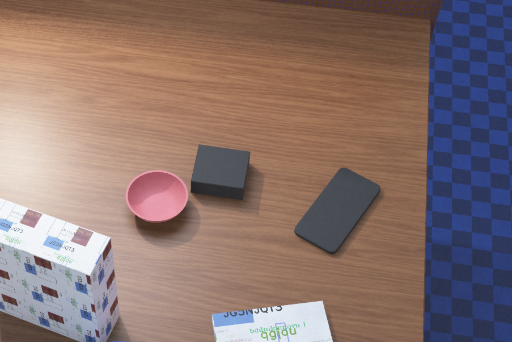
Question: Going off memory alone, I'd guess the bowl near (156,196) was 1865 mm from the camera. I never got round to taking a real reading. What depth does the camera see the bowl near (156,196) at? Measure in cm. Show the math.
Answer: True span ~ 9.3 cm
Edge pixels: (126, 196), (187, 196)
Span in pixels = 187 - 126 = 61 px
Focal length ~ 930 px
Distance from the camera = focal length * true span / span in pixels = 930 * 9.3 / 61 = 141.8 cm
